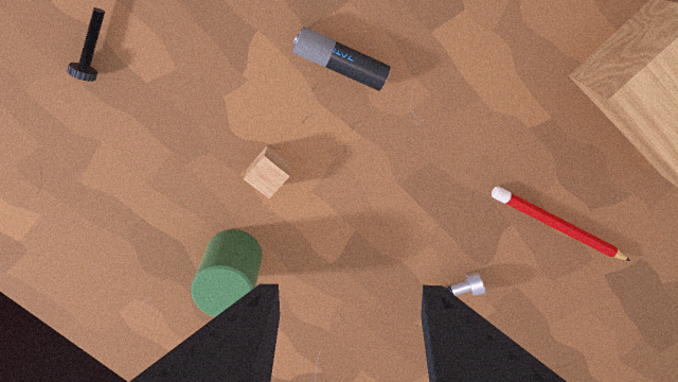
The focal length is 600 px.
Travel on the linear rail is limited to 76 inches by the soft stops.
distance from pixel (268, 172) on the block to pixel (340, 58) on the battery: 2.8 inches
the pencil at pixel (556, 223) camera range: 13.8 inches
